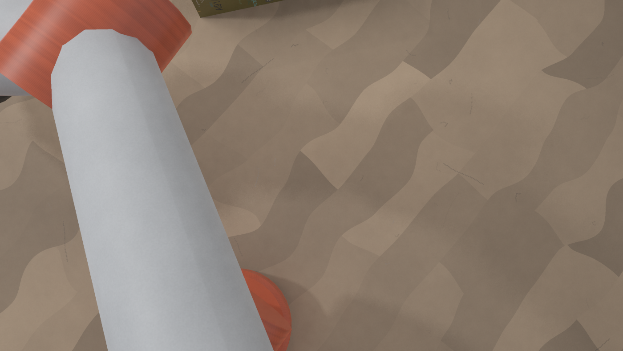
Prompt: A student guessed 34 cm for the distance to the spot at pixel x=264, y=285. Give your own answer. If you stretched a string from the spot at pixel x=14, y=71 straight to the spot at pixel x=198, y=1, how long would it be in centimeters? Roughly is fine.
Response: 25 cm

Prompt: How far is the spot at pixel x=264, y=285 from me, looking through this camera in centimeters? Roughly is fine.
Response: 45 cm

